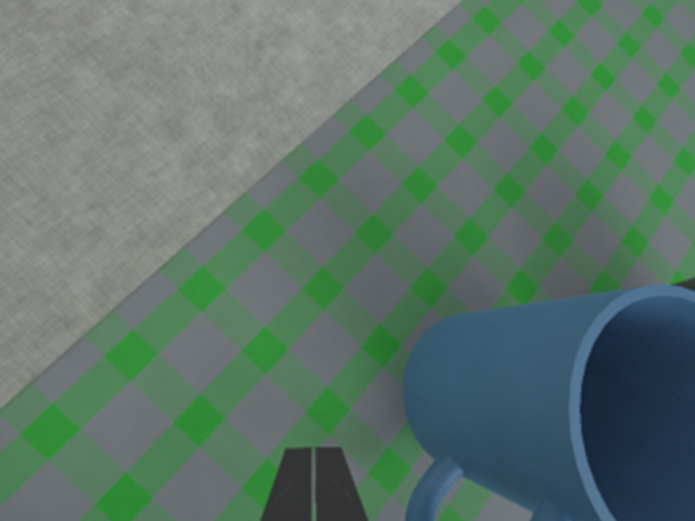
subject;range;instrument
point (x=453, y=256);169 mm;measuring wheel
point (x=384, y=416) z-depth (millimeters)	147
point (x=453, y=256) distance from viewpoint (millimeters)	169
